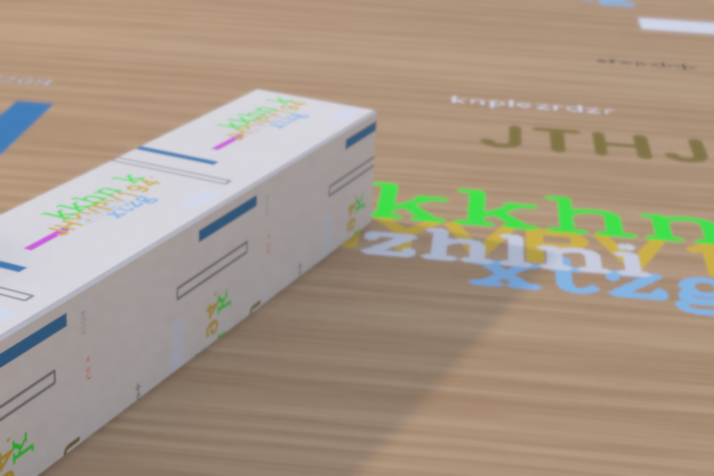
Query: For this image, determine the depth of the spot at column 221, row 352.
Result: 36.5 centimetres
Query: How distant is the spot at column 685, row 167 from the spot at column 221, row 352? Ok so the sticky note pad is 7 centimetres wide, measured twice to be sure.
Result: 22.5 centimetres
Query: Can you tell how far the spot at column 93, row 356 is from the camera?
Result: 31.7 centimetres
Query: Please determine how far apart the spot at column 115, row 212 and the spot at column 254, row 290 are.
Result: 5.2 centimetres
